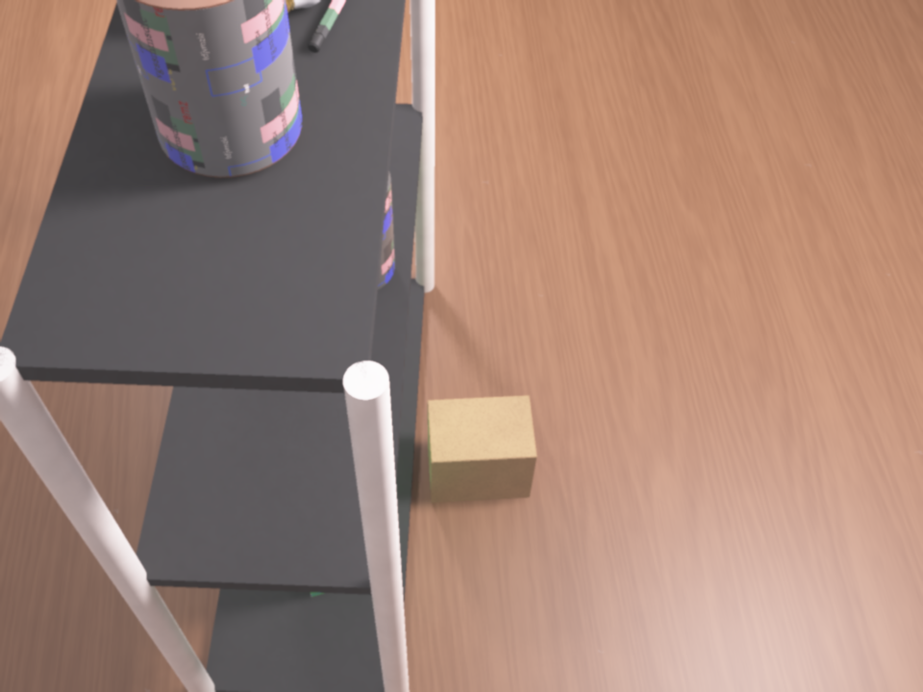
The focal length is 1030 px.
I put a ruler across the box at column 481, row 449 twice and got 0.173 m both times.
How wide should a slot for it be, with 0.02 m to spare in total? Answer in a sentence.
Going by the figure you gave, it's 0.193 m.
